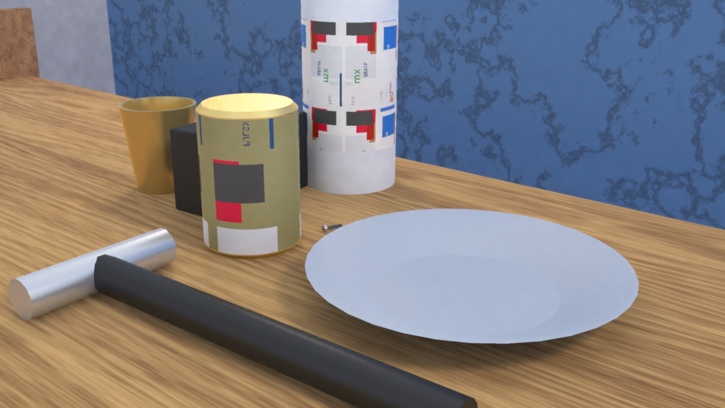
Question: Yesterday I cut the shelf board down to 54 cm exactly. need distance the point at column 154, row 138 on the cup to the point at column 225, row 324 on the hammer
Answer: Approx. 30.2 cm

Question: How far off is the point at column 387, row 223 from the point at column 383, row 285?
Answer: Approx. 7.5 cm

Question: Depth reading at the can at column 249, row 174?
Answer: Approx. 53.7 cm

